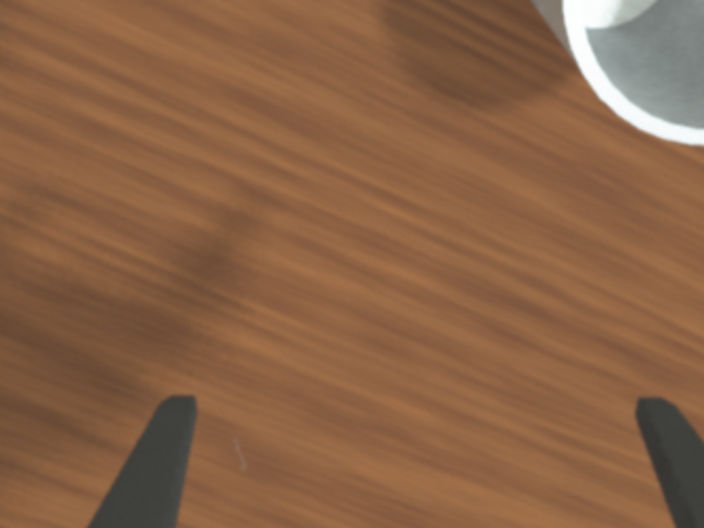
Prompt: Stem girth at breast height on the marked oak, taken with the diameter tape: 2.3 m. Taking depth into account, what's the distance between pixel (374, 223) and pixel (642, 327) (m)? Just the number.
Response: 0.097

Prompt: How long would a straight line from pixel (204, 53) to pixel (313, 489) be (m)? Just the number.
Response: 0.155

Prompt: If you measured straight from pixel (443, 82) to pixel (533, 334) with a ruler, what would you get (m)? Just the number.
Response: 0.09

